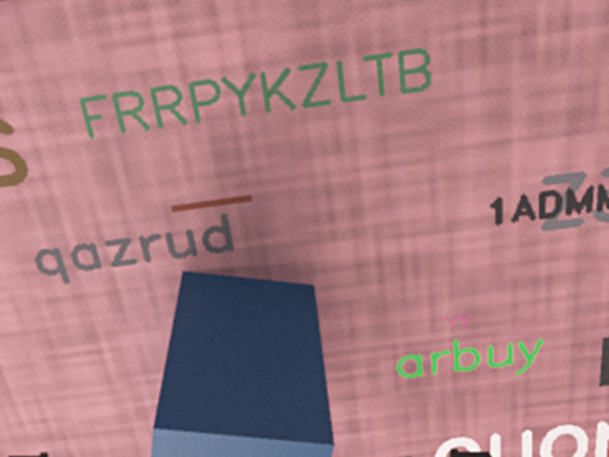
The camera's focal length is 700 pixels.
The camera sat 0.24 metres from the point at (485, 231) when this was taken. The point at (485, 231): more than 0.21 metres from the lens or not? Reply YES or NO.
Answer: YES.
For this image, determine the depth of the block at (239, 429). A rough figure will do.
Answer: Approximately 0.18 metres.
